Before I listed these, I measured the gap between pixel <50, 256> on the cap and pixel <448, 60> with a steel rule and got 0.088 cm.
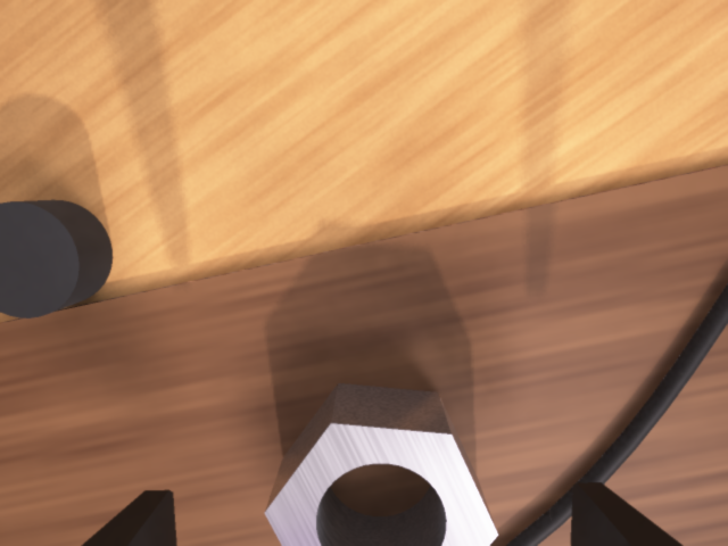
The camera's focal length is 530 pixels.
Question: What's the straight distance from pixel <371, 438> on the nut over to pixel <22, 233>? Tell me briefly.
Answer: About 0.077 m, straight-line.

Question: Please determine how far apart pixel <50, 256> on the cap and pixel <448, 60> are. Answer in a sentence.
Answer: 0.088 cm can't be right. It looks like about 0.088 m.

